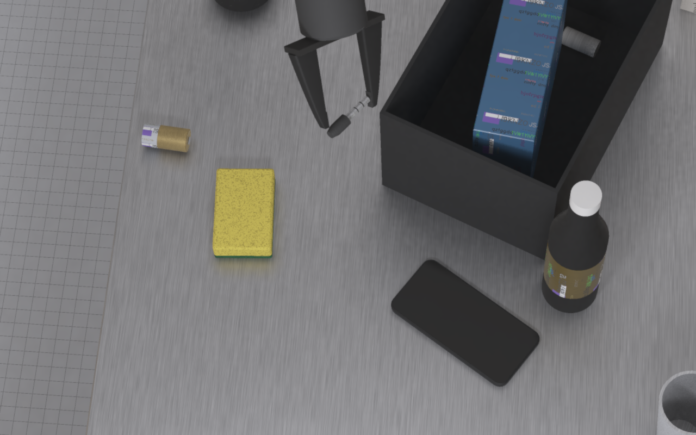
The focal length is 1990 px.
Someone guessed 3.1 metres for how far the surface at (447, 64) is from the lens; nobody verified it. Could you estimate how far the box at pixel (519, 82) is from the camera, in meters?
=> 2.04 metres
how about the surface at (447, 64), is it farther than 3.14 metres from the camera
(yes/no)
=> no
